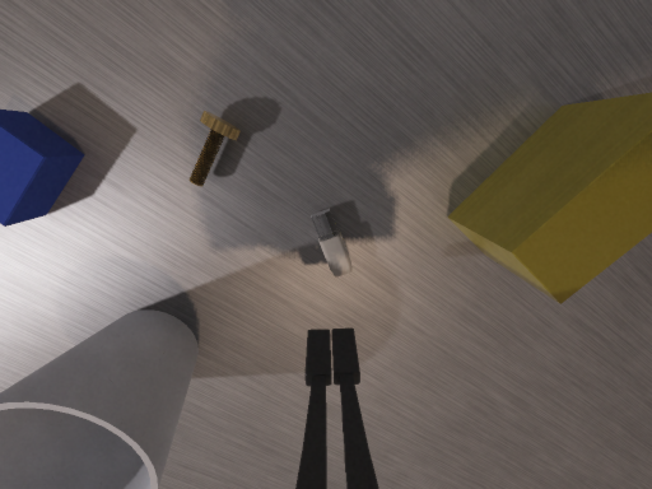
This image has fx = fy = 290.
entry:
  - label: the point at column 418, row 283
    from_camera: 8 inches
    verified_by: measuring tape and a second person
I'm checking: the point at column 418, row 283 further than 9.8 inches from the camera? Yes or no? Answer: no
